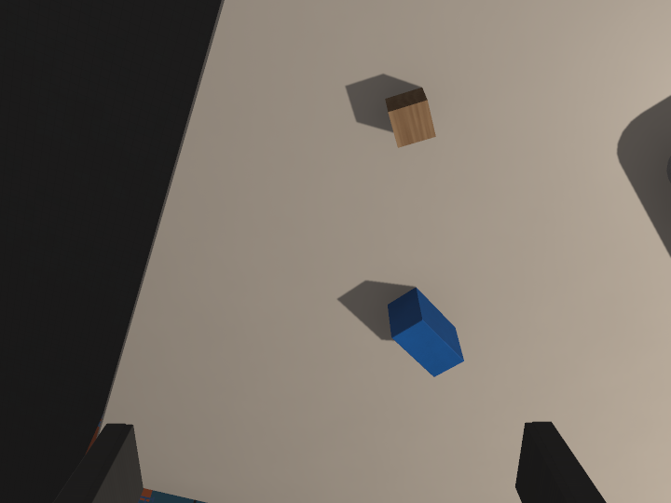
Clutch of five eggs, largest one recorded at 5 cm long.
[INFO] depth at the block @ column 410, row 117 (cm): 37
